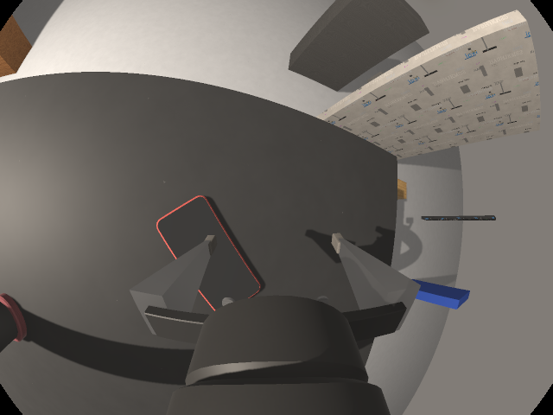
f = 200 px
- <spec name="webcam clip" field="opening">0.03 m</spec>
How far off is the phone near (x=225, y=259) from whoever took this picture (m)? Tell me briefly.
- The camera is 0.26 m from the phone near (x=225, y=259).
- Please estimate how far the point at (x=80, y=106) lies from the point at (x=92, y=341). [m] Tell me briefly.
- It's about 0.36 m.
